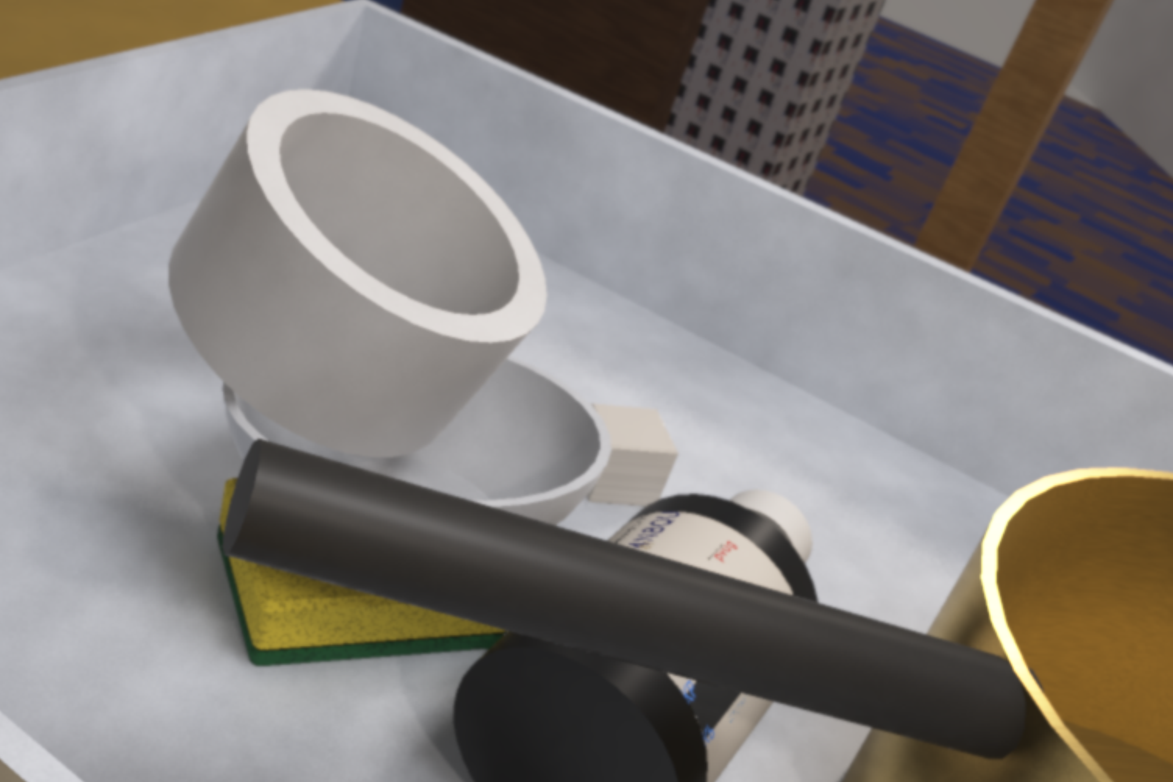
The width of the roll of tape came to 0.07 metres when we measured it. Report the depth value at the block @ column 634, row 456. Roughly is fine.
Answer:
roughly 0.35 metres
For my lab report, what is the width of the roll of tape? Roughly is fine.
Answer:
0.07 metres
